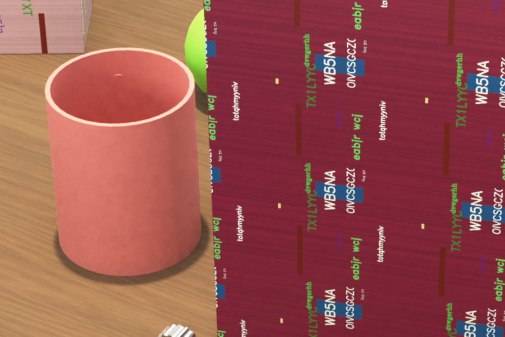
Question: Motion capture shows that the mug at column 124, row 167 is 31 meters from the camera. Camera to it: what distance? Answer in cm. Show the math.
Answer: 31 meters can't be right, so I'll go by the picture.
True size: about 9.0 cm
Edge pixels: (52, 168), (197, 154)
Size in pixels = sqrt((197 - 52)^2 + (168 - 154)^2) = 146 px
Focal length: about 2000 px
Distance from the camera = focal length * true size / size in pixels = 2000 * 9.0 / 146 = 123.3 cm
